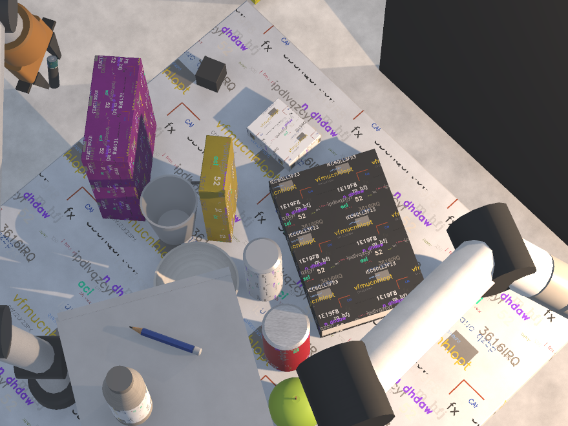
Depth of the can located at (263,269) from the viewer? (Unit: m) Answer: About 2.02m.
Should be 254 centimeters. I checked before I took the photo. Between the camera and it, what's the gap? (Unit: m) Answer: 2.54m.
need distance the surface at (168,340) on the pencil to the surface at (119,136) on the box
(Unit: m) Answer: About 0.4m.
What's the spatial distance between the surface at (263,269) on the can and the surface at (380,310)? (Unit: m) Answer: About 0.24m.
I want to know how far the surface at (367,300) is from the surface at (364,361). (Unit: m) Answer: About 0.76m.
